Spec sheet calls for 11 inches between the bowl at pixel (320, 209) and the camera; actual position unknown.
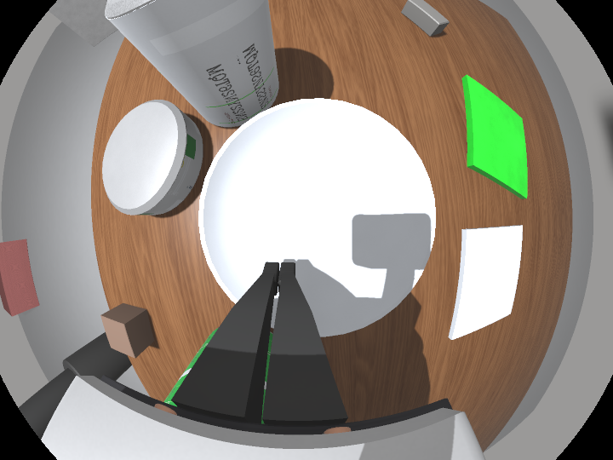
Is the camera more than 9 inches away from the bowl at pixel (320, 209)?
No.
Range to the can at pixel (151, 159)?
4 inches.
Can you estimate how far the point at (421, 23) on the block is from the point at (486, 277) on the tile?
11 inches.
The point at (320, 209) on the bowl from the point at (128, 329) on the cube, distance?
7 inches.
